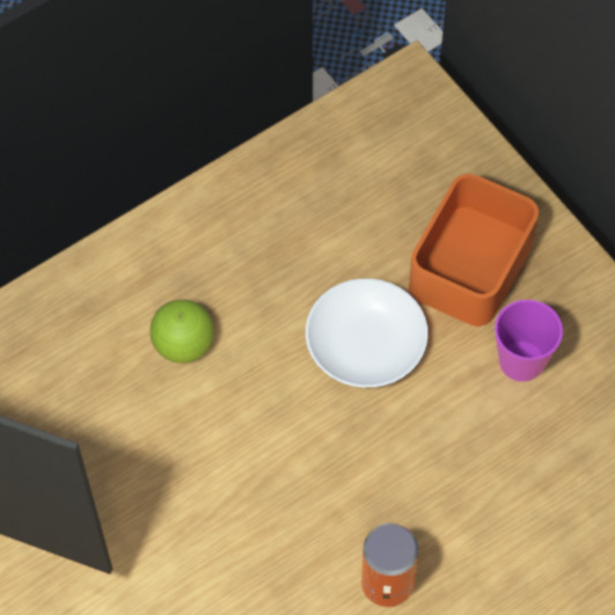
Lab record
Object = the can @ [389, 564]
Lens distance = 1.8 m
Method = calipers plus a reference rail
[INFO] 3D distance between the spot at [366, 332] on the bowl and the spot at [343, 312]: 0.03 m.
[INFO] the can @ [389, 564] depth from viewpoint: 1.8 m.
